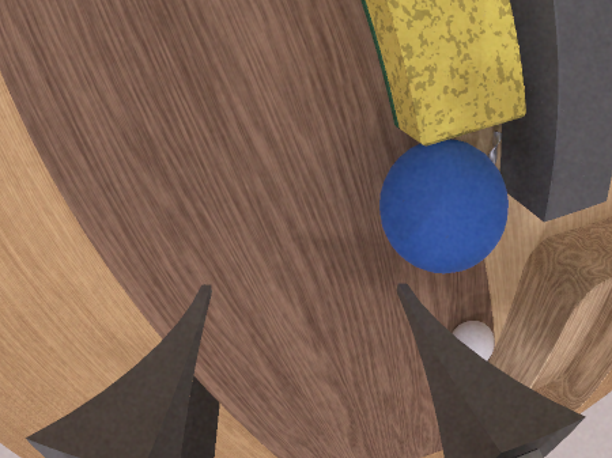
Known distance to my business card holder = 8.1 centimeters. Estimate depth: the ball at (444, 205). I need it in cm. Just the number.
13

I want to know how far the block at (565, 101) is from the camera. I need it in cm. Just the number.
12.2

